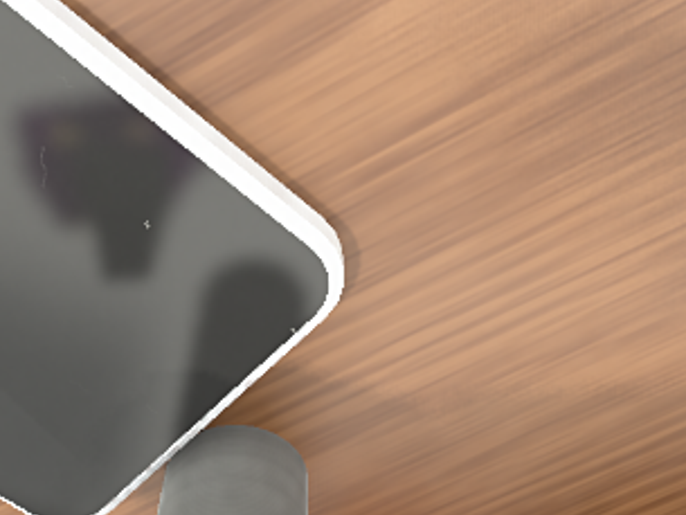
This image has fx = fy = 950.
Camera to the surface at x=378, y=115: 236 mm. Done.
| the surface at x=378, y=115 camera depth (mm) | 236 |
